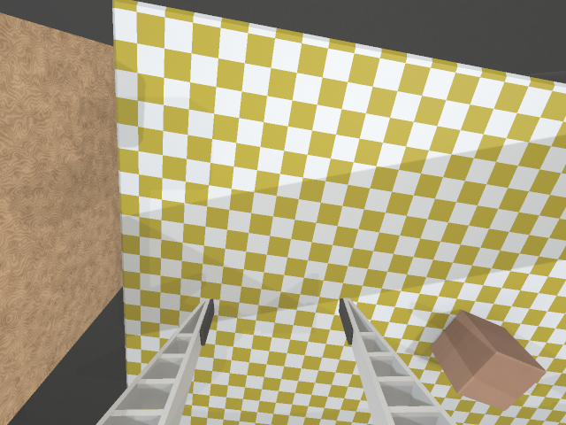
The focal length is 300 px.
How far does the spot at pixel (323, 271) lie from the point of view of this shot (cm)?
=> The spot at pixel (323, 271) has a depth from the camera of 18.2 centimeters.
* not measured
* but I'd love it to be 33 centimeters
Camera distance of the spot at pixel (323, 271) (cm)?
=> The spot at pixel (323, 271) has a depth from the camera of 18.2 centimeters.
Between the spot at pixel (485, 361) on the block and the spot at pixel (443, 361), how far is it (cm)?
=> The vector from the spot at pixel (485, 361) on the block to the spot at pixel (443, 361) has a length of 2.9 centimeters.
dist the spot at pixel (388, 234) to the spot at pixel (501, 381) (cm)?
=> The distance from the spot at pixel (388, 234) to the spot at pixel (501, 381) is 10.4 centimeters.
